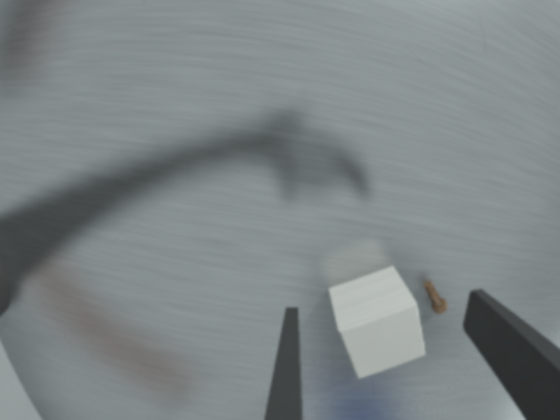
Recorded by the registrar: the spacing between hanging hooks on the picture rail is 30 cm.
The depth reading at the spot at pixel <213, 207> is 16.3 cm.
